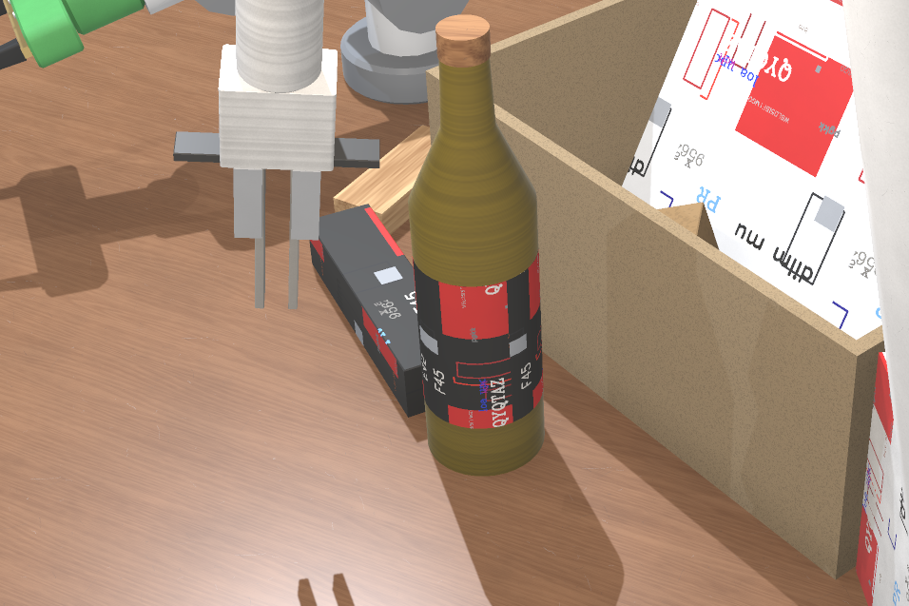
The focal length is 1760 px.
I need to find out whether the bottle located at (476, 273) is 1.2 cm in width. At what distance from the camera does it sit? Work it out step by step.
Physical size ~ 7.4 cm
Opposite edges: (411, 247), (537, 242)
Size in pixels = sqrt((537 - 411)**2 + (247 - 242)**2) = 126 px
Depth = focal length * physical size / size in pixels = 1760 * 7.4 / 126 = 103.4 cm
